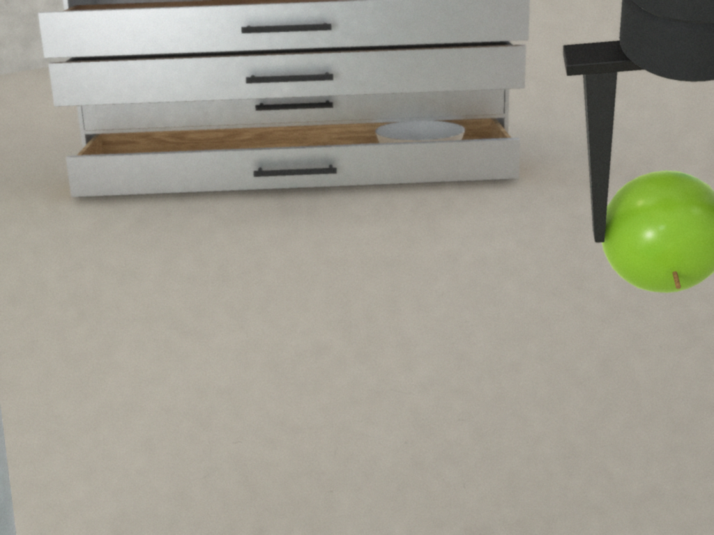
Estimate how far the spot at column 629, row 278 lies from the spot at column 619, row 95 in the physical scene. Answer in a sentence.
The segment joining the spot at column 619, row 95 and the spot at column 629, row 278 has a length of 2161 mm.
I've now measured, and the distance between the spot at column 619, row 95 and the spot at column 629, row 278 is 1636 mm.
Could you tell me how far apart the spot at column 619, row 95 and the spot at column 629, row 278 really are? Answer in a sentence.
The distance from the spot at column 619, row 95 to the spot at column 629, row 278 is 1636 mm.
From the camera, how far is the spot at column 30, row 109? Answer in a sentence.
The spot at column 30, row 109 has a depth from the camera of 2010 mm.
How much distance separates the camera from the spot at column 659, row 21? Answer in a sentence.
Measured from the camera, the spot at column 659, row 21 is 313 mm away.
